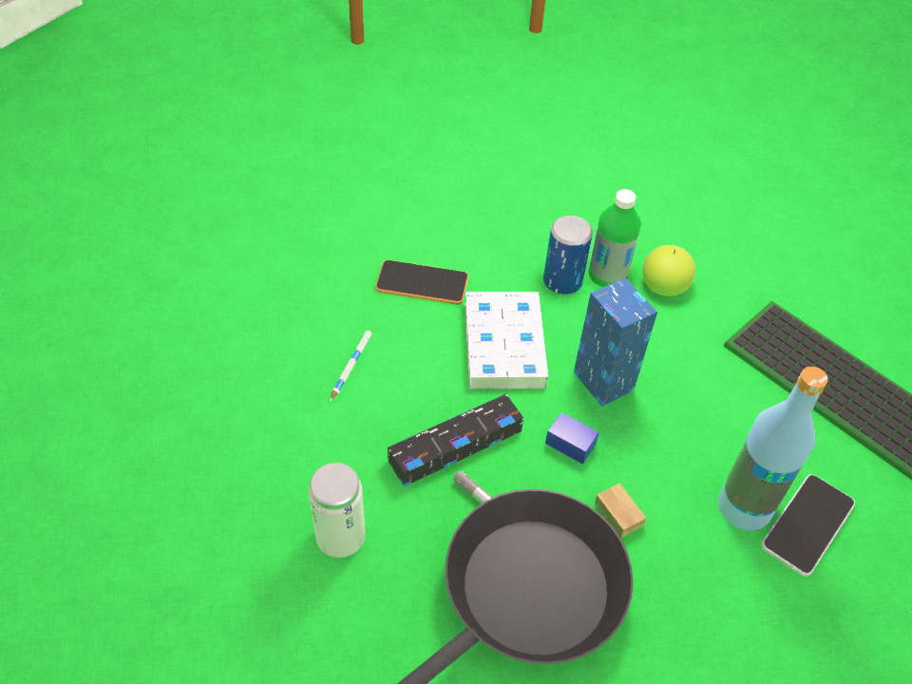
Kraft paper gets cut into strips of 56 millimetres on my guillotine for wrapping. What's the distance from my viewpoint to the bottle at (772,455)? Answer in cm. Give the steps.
True span ≈ 7.6 cm
Opposite edges: (749, 431), (804, 463)
Span in pixels = √((804 − 749)² + (463 − 431)²) = 64 px
Focal length ≈ 970 px
Distance from the camera = focal length × true span ÷ span in pixels = 970 × 7.6 ÷ 64 = 115.2 cm
